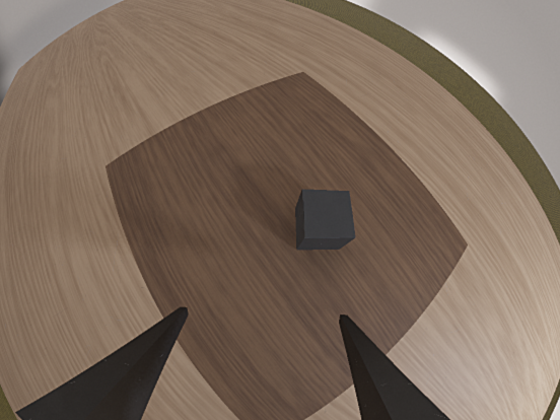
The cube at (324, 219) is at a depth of 6 inches.
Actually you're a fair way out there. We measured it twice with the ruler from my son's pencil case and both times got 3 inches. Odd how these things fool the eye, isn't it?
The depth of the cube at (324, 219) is 3 inches.
